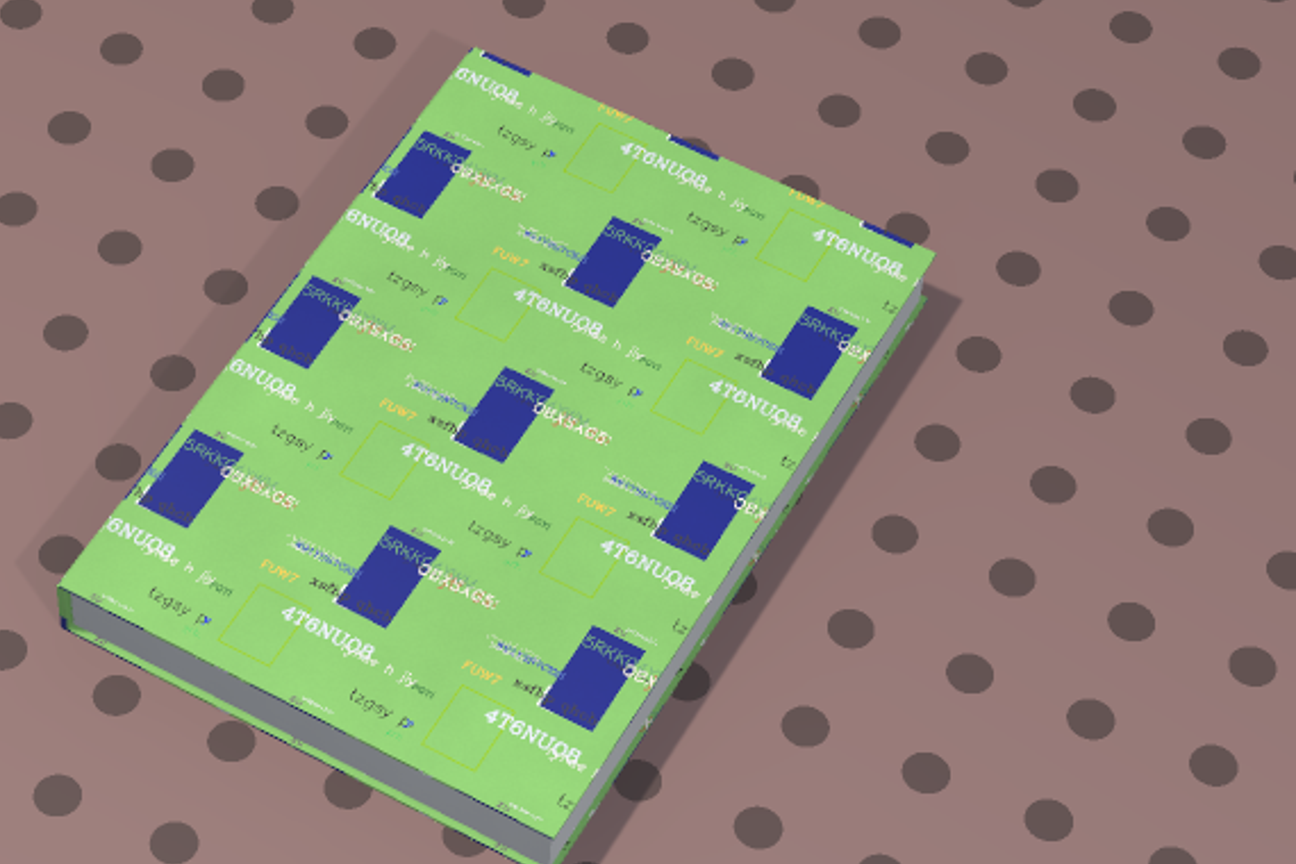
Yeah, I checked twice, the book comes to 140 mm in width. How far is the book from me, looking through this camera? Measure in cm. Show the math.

Physical span ~ 14.0 cm, as given
Edges: (279, 298), (734, 594)
Apparent span = sqrt((734 - 279)**2 + (594 - 298)**2) = 543 px
Focal length ~ 3920 px
Depth = focal length * physical span / apparent span = 3920 * 14.0 / 543 = 101.1 cm
